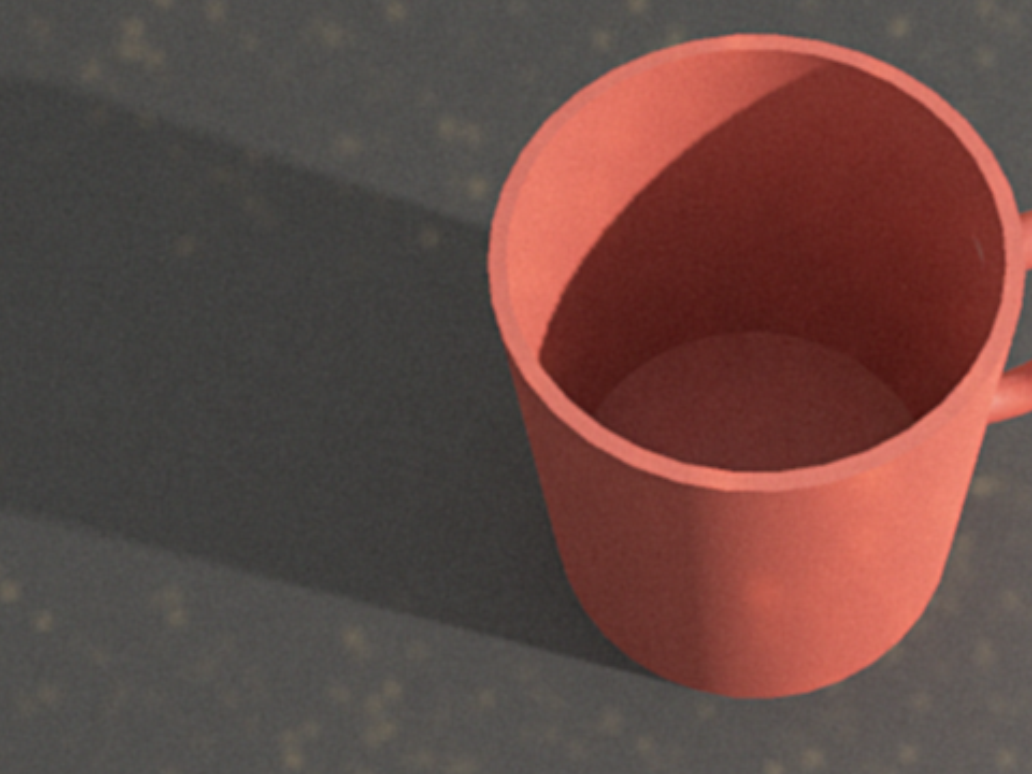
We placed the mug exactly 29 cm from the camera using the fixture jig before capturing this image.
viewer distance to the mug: 29 cm.
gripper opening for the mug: 8 cm.
